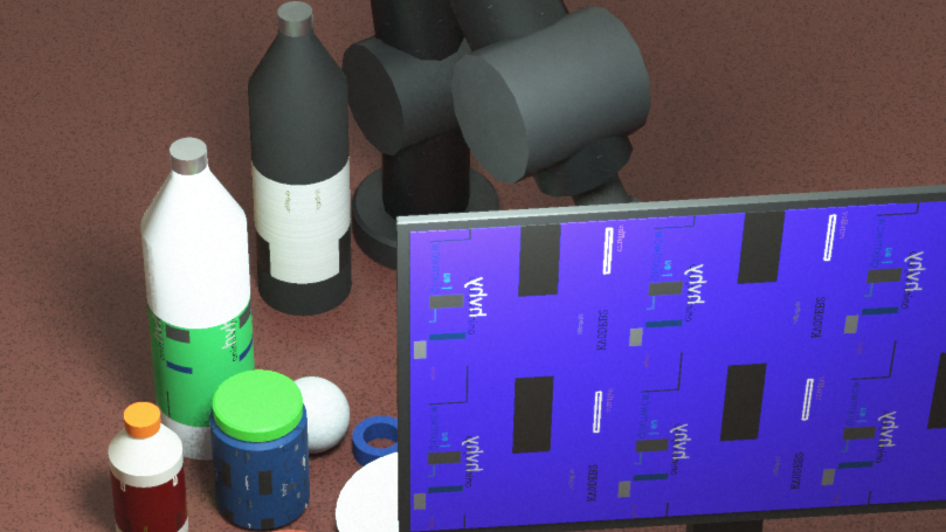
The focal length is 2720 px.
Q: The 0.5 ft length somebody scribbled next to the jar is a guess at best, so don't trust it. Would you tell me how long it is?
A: 0.4 ft
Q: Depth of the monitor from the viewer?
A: 6.7 ft
